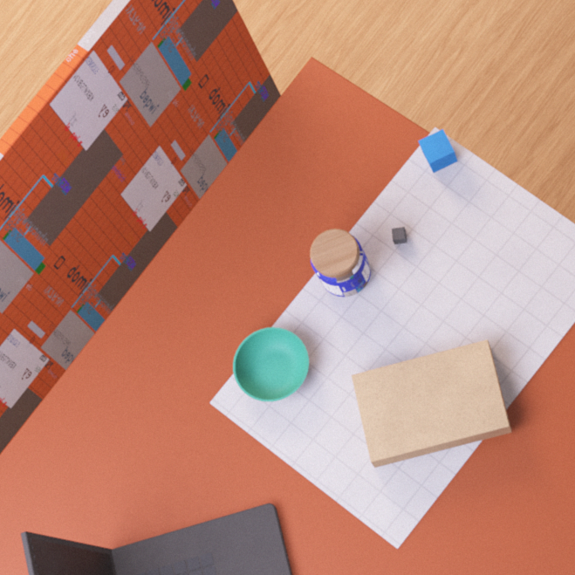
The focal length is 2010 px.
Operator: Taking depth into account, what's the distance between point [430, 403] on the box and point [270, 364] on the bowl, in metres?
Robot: 0.24 meters
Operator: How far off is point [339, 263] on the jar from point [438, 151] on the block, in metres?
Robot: 0.23 meters
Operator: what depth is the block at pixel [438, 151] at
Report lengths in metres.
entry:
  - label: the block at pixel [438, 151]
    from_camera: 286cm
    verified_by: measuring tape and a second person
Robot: 2.86 meters
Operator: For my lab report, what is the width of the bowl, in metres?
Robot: 0.11 meters
